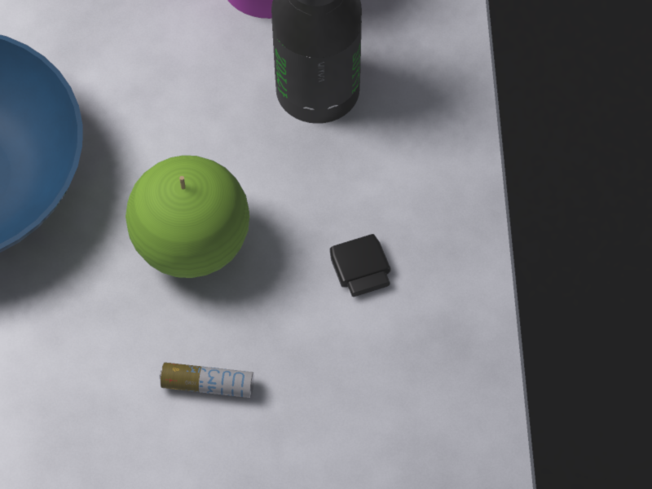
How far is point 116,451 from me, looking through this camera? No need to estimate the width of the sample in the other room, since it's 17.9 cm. 89.2 cm
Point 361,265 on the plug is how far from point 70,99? 19.4 cm
